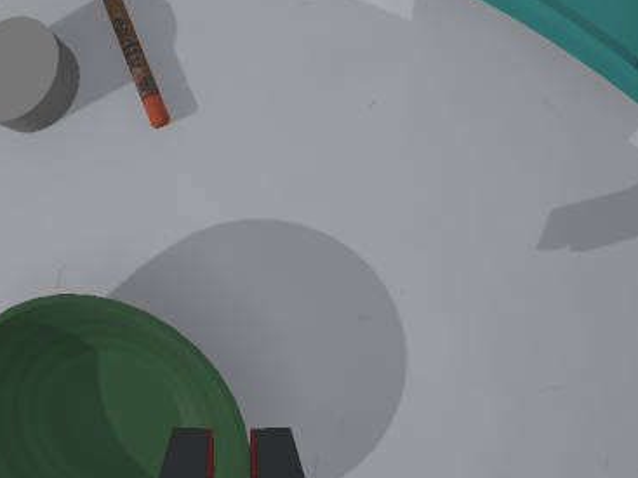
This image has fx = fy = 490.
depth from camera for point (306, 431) 204 mm
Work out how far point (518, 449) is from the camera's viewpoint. 220 mm
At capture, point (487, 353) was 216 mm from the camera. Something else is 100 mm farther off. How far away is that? 316 mm
